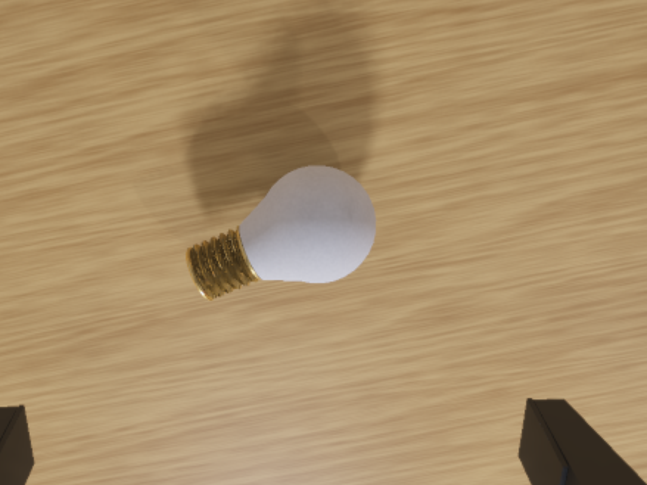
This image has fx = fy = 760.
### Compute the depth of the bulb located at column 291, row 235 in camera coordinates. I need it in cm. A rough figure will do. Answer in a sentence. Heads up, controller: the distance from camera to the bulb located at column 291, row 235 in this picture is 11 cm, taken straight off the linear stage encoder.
That's given as 11 cm.

